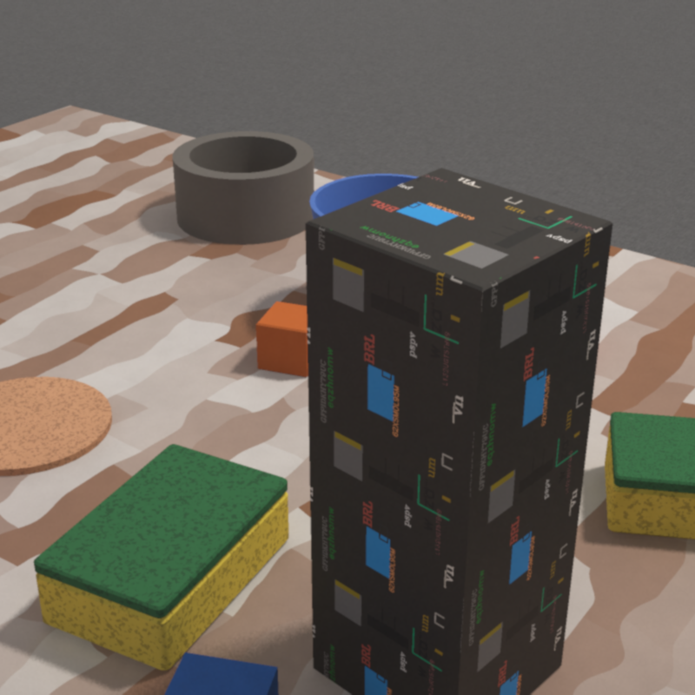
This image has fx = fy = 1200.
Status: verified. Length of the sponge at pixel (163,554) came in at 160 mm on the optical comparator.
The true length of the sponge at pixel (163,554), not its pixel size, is 160 mm.
